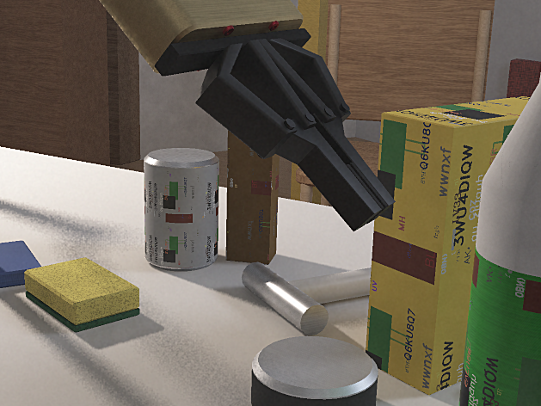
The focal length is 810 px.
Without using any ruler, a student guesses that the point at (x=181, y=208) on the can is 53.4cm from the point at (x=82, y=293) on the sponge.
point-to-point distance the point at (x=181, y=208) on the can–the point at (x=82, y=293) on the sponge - 14.5cm
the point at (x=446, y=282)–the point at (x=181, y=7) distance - 32cm
